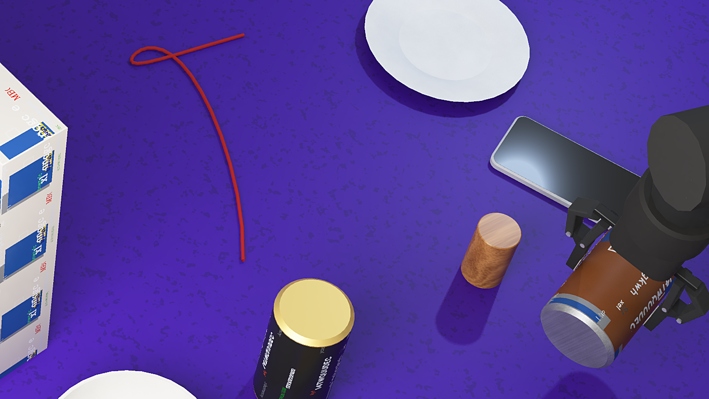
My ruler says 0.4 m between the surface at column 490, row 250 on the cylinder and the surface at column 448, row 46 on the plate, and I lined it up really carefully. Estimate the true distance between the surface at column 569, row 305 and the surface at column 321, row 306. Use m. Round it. 0.3 m.
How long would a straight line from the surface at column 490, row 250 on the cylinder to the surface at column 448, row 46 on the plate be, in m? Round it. 0.4 m.
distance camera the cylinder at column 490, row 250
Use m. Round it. 2 m.
